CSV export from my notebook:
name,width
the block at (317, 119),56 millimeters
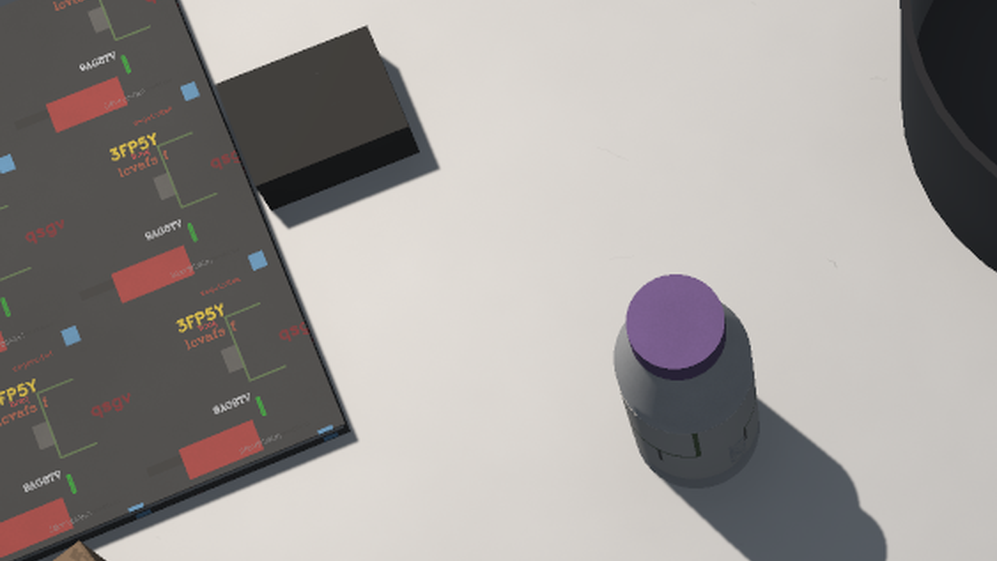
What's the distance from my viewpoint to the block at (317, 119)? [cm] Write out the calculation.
True size ≈ 5.6 cm (from the question)
Endpoints: (242, 148), (392, 88)
Size in pixels = √((392 - 242)² + (148 - 88)²) = 162 px
Focal length ≈ 2590 px
Distance from the camera = focal length × true size / size in pixels = 2590 × 5.6 / 162 = 89.5 cm
